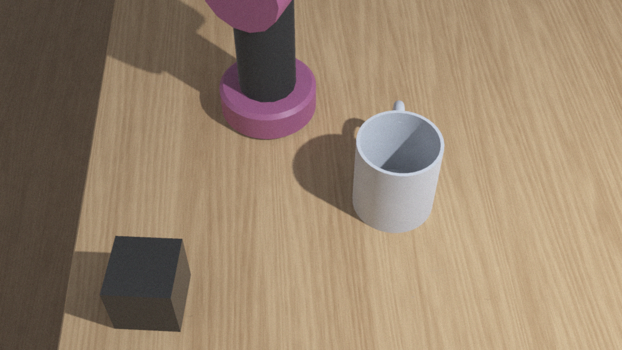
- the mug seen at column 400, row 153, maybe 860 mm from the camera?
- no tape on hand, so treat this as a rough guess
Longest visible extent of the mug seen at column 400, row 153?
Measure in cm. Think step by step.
Distance ≈ 66.8 cm
Endpoints: (382, 230), (406, 111)
Size in the image = √((406 − 382)² + (230 − 111)²) = 121 px
Focal length ≈ 750 px
Physical size = distance × size in the image ÷ focal length = 66.8 × 121 ÷ 750 = 10.8 cm
